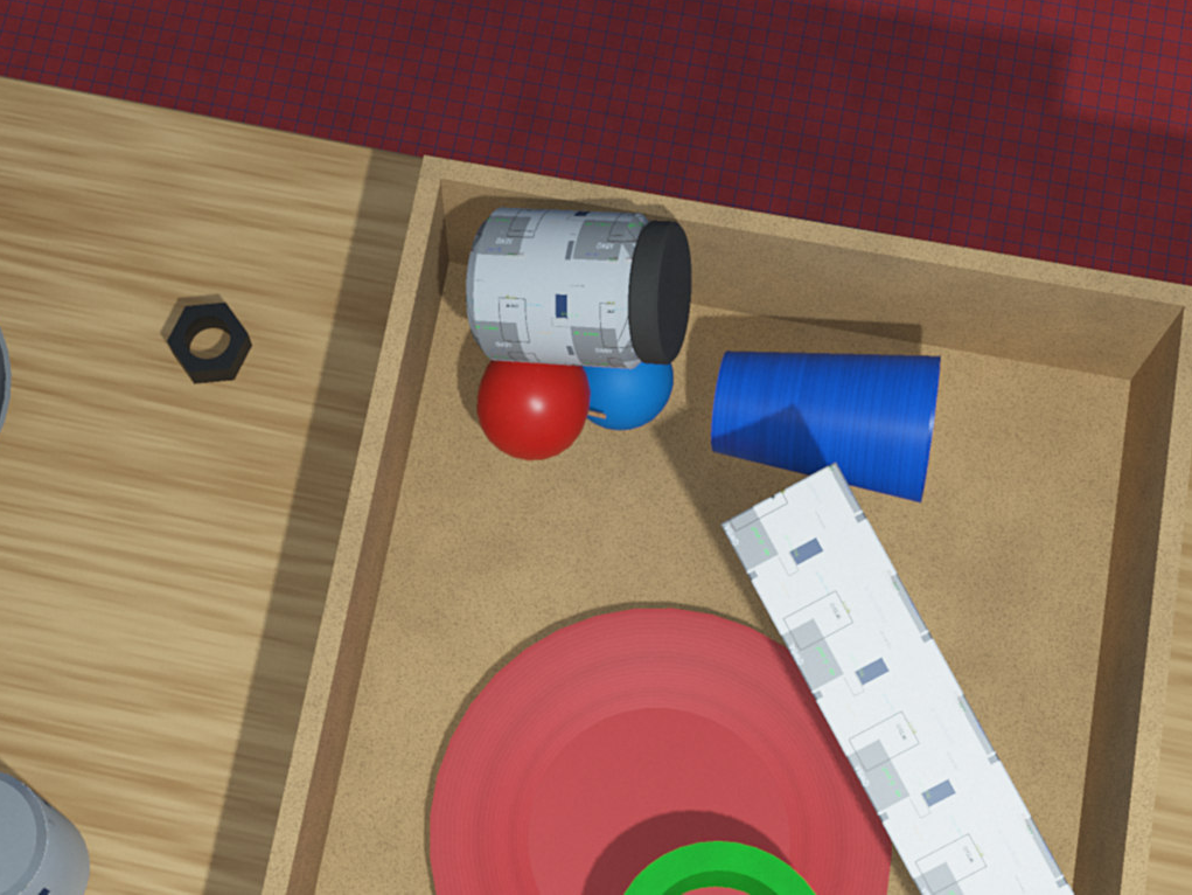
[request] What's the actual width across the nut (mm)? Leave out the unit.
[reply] 40
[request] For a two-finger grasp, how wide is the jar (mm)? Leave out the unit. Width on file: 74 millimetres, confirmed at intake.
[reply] 74
